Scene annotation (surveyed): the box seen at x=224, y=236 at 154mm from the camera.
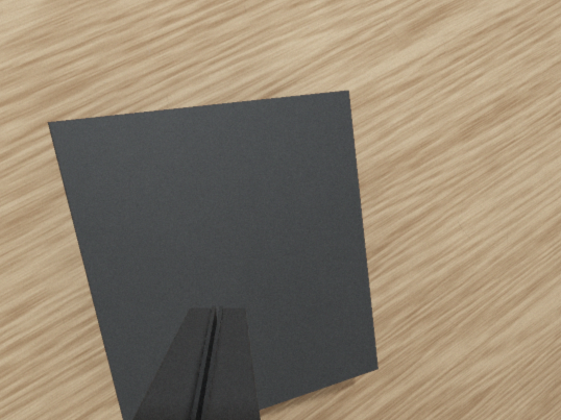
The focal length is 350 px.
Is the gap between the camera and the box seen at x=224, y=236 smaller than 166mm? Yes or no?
yes
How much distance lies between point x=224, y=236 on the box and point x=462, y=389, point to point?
220mm
